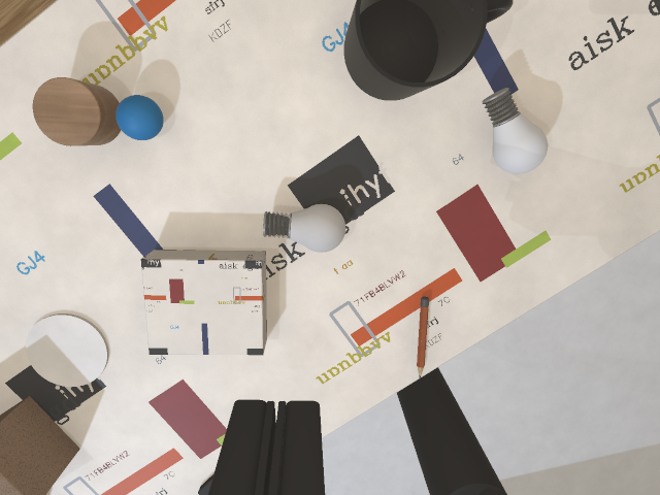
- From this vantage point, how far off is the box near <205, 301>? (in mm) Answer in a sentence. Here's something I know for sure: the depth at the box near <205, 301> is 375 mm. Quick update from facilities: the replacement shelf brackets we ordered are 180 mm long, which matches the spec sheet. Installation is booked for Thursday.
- The depth is 375 mm.
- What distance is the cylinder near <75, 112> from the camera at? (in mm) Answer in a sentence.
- That's 326 mm.
